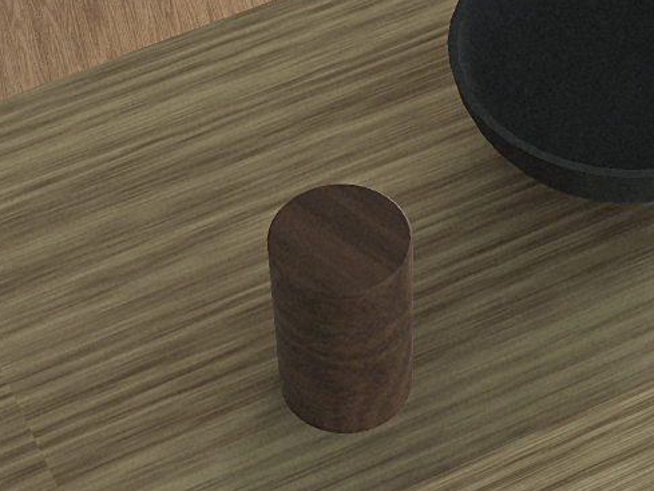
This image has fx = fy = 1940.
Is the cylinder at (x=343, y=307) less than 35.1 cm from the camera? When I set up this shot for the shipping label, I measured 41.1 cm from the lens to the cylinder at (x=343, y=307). nope
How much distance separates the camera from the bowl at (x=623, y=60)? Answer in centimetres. It's 51.7 cm away.
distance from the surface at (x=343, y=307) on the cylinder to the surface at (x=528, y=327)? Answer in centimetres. Straight line: 7.2 cm.
